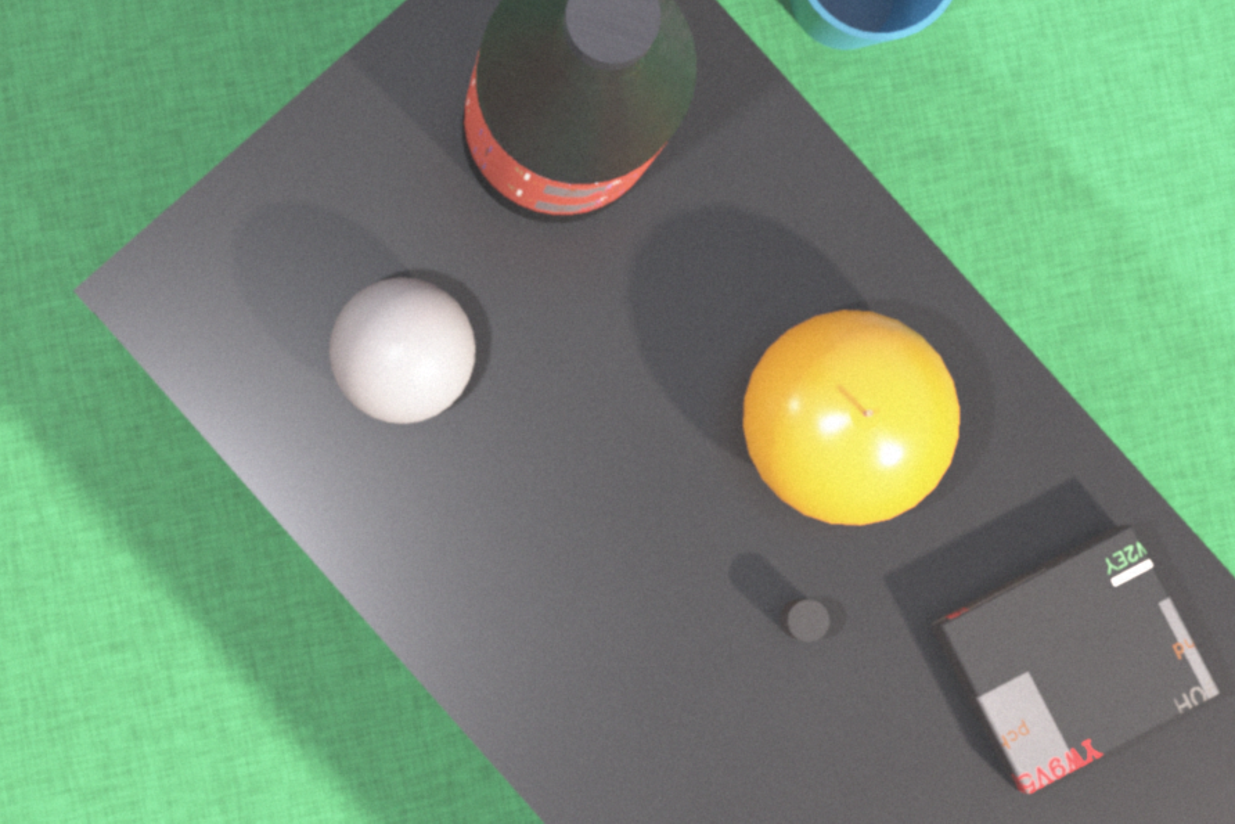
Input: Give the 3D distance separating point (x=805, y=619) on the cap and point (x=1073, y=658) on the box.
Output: 0.3 feet
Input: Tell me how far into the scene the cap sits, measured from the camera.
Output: 4.4 feet
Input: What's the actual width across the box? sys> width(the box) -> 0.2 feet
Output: 0.2 feet
